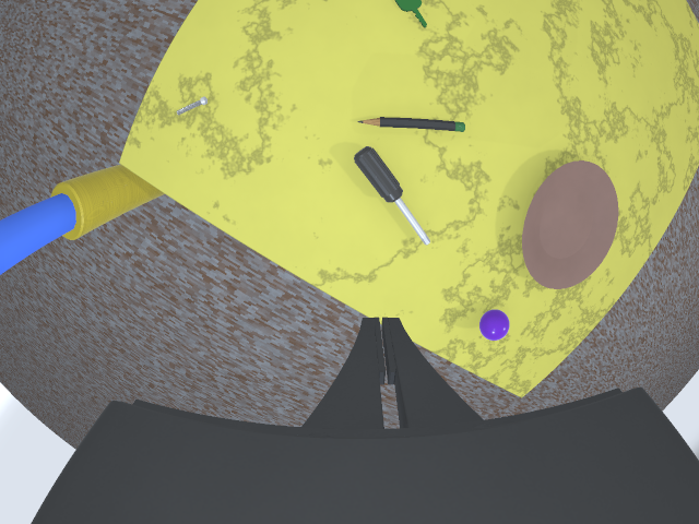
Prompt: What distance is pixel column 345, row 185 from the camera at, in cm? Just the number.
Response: 31.5

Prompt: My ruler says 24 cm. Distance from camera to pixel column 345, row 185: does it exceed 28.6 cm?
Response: no

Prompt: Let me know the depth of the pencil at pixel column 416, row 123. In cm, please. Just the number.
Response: 21.1

